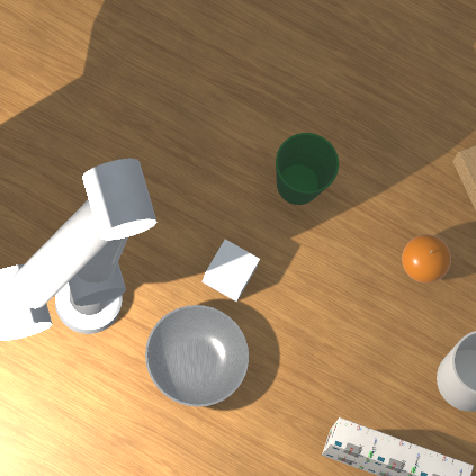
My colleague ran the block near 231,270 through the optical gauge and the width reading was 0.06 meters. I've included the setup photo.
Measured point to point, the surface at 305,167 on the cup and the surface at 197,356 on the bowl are 0.34 meters apart.
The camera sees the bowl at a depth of 3.42 meters.
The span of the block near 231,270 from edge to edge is 0.06 meters.
